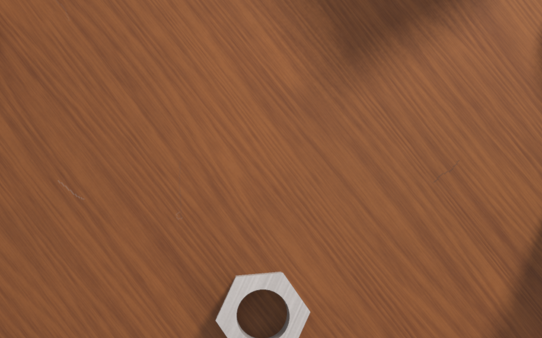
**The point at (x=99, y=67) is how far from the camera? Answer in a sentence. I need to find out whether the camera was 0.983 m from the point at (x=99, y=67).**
Along the camera's viewing axis, the point at (x=99, y=67) is 0.358 m out.

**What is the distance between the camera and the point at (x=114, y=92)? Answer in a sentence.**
In camera coordinates, the point at (x=114, y=92) has a depth of 0.357 m.

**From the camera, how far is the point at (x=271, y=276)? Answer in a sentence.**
The camera sees the point at (x=271, y=276) at a depth of 0.336 m.

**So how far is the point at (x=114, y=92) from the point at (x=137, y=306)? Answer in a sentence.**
The vector from the point at (x=114, y=92) to the point at (x=137, y=306) has a length of 0.089 m.

